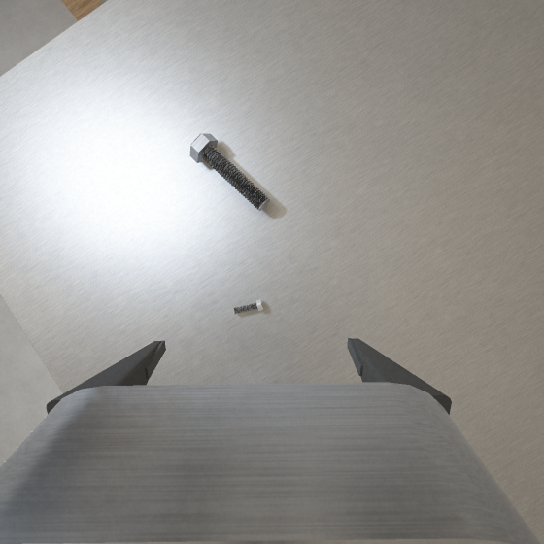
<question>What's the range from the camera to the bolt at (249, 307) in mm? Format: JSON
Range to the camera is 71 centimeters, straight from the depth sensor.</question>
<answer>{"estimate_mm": 710}</answer>
